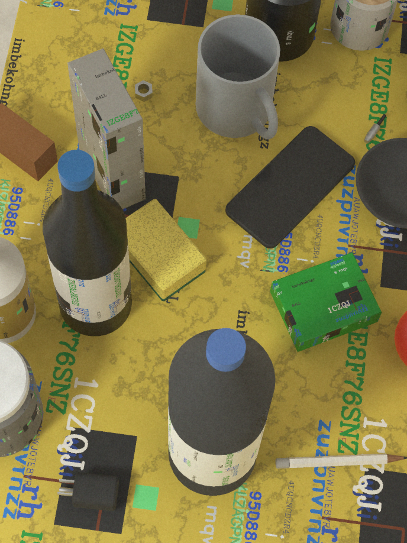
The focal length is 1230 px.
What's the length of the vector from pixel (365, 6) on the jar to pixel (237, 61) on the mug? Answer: roughly 15.3 cm
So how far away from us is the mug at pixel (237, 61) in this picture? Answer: roughly 137 cm
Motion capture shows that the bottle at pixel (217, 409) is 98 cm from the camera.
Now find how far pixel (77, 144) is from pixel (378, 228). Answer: roughly 34.5 cm
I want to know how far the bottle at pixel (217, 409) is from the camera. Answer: 98 cm
